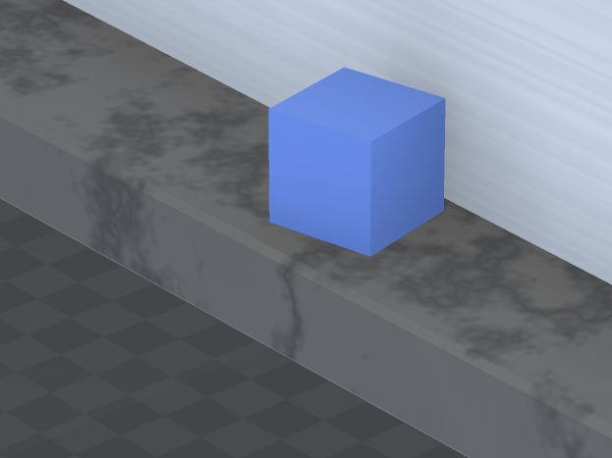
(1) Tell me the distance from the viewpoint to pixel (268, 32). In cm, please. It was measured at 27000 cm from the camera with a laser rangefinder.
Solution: It looks closer to 93.7 cm, so I'd double-check that 27000 cm.
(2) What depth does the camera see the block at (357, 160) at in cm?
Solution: Approximately 85.7 cm
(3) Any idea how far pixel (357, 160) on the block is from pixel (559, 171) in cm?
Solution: Approximately 5.1 cm
